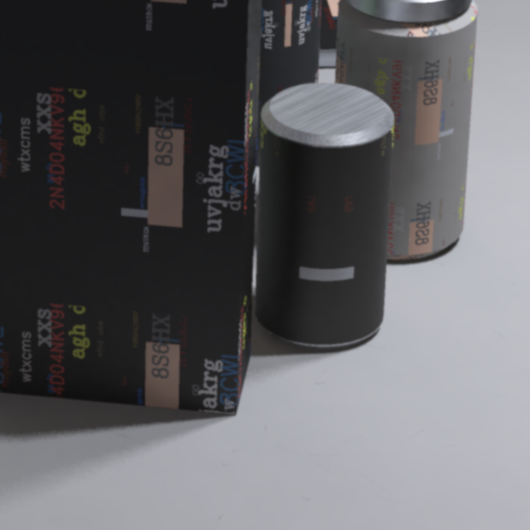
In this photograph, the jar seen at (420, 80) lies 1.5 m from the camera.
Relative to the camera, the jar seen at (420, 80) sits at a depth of 1.5 m.
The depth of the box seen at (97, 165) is 1.38 m.
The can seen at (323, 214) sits 1.44 m from the camera.
